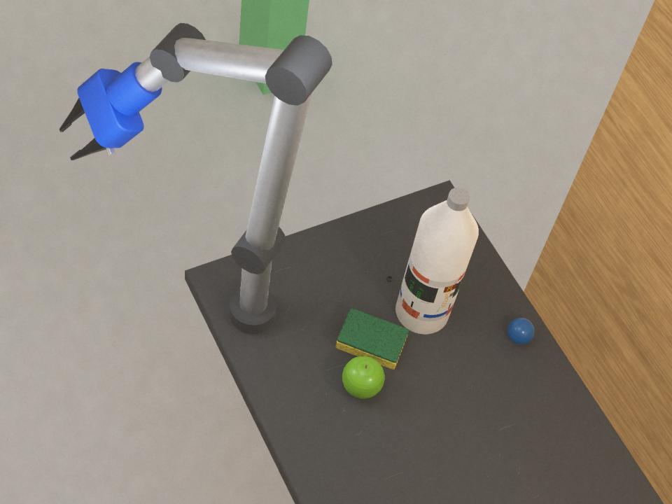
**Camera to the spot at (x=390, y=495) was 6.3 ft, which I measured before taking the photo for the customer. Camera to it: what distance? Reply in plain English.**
The spot at (x=390, y=495) sits 6.3 ft from the camera.

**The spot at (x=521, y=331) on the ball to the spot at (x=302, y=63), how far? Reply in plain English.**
A string stretched from the spot at (x=521, y=331) on the ball to the spot at (x=302, y=63) would measure 2.6 ft.

